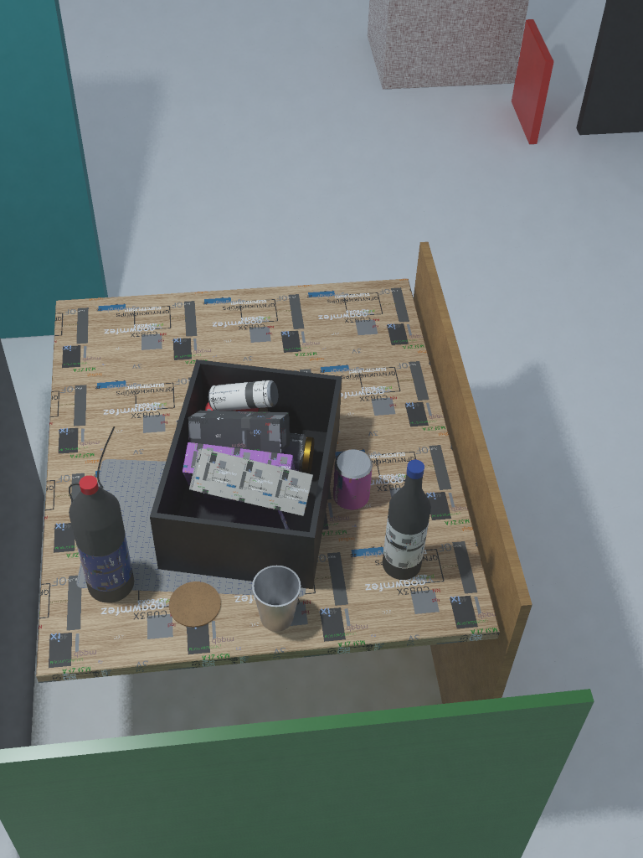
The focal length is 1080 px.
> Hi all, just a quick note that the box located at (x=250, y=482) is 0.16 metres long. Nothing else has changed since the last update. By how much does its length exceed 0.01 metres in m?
0.15 metres
